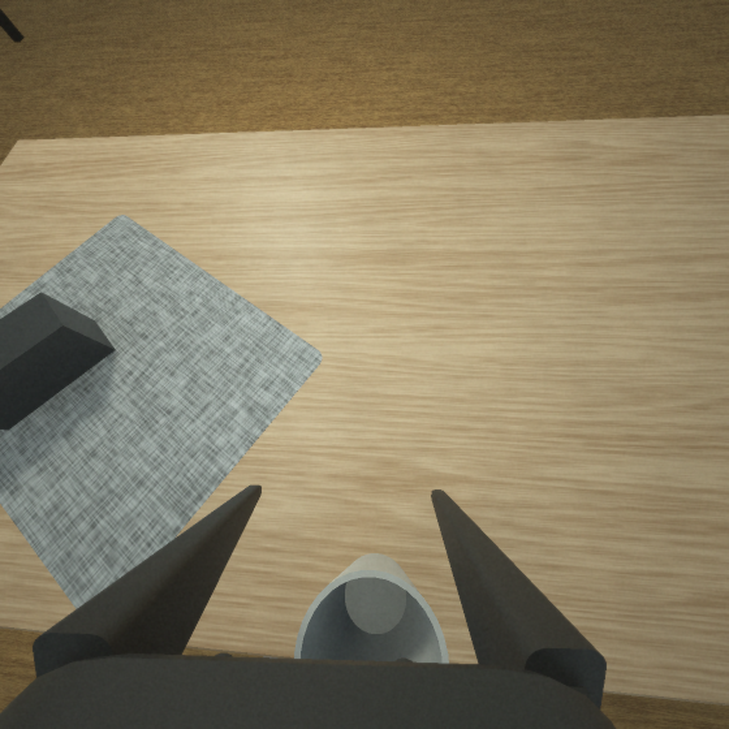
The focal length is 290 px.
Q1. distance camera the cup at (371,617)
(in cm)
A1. 20.2 cm

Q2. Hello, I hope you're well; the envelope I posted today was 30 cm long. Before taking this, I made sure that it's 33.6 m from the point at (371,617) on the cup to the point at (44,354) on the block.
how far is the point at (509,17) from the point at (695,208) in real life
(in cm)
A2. 244 cm

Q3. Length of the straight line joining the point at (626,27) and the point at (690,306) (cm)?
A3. 255.6 cm

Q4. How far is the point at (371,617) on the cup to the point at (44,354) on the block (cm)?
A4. About 33.6 cm, going by the photo. Is 33.6 m a typo?

